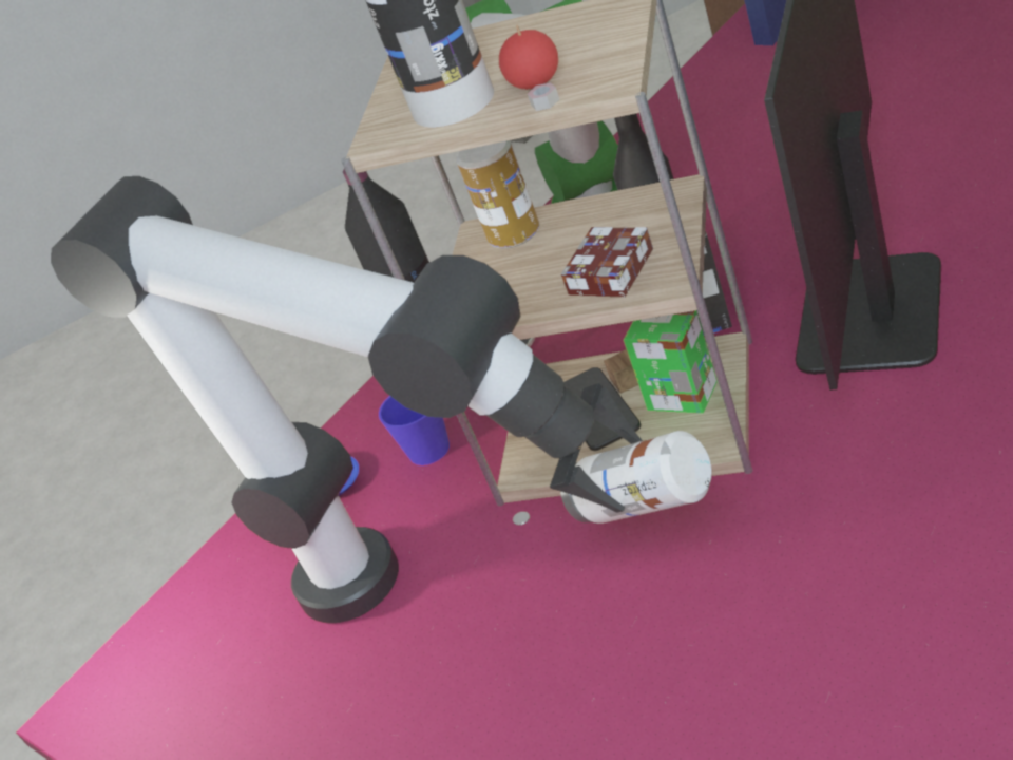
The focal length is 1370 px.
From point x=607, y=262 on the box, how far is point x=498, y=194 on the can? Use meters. 0.17 meters
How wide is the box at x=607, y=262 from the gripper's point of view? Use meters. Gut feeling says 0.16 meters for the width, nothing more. 0.08 meters
